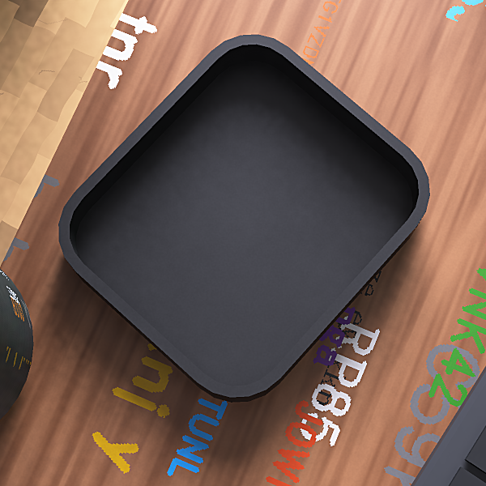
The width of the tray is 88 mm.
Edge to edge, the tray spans 88 mm.
